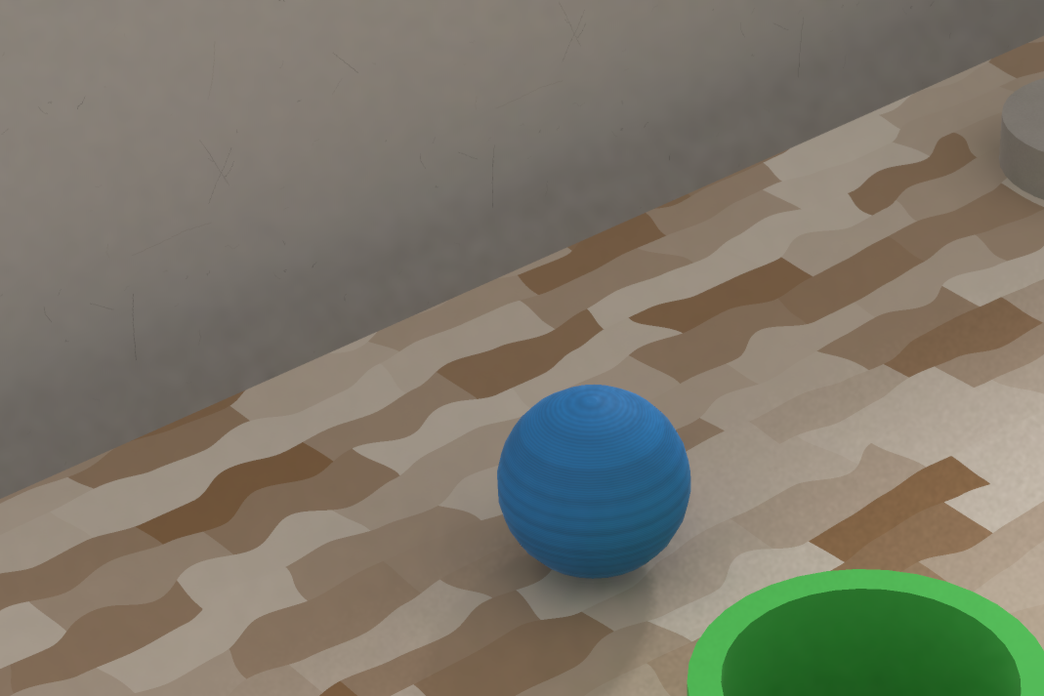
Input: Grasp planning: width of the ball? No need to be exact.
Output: Looks like 6 centimetres.
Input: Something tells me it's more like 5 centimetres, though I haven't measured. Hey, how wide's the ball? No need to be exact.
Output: Maybe 6 centimetres.
